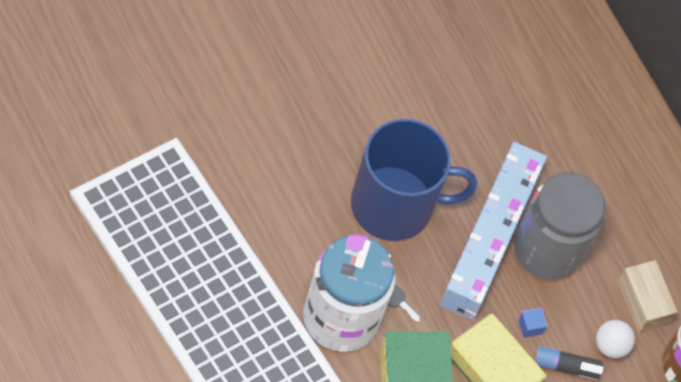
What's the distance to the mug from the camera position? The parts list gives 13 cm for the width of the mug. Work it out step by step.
Physical size ≈ 13.0 cm (from the question)
Edge pixels: (356, 220), (446, 143)
Size in pixels = sqrt((446 - 356)^2 + (220 - 143)^2) = 118 px
Focal length ≈ 2240 px
Distance = focal length * physical size / size in pixels = 2240 * 13.0 / 118 = 246.8 cm
